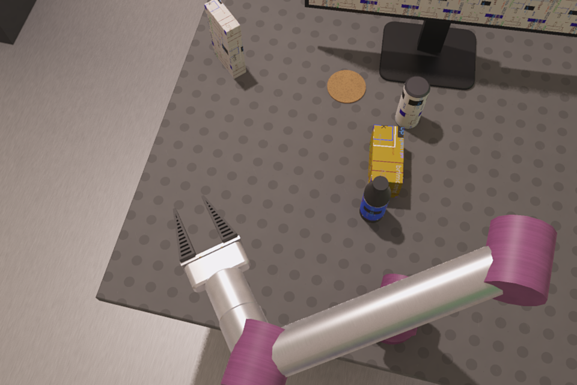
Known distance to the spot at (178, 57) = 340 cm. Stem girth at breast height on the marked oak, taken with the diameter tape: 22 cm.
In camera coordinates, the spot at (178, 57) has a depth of 340 cm.
